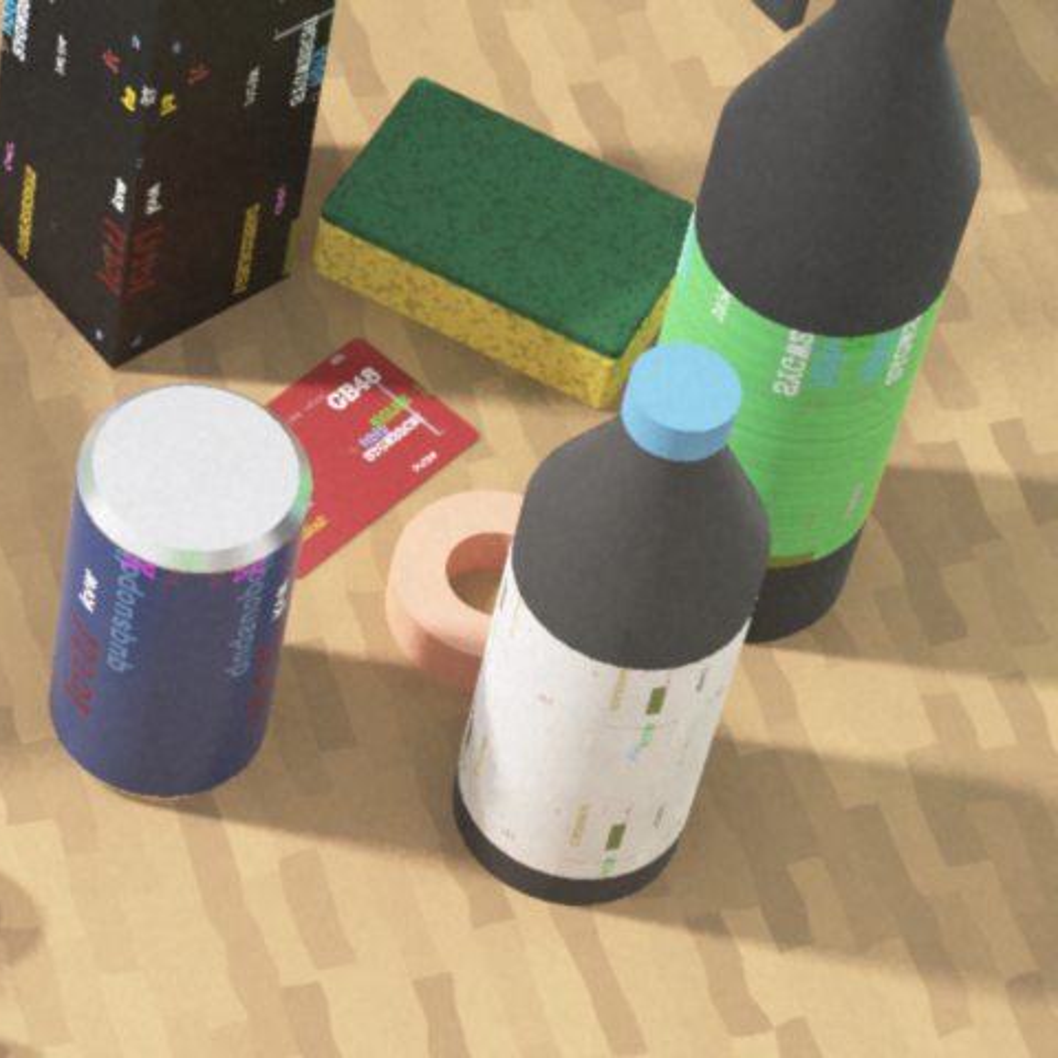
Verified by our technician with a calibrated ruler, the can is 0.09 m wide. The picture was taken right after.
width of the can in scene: 0.09 m
